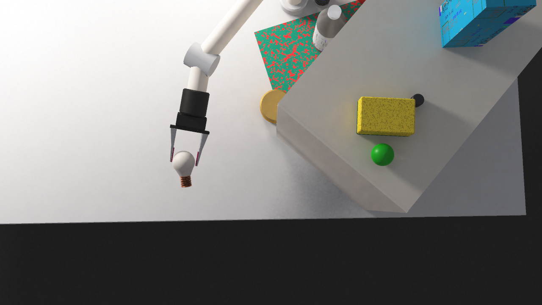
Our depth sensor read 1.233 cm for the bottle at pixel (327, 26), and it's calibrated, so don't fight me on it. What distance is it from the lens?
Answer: Roughly 1.233 metres. The 1.233 cm figure must have the wrong number or unit.
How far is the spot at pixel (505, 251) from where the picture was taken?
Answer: approximately 2.177 metres
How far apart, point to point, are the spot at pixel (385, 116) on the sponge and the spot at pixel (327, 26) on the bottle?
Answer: approximately 0.4 metres
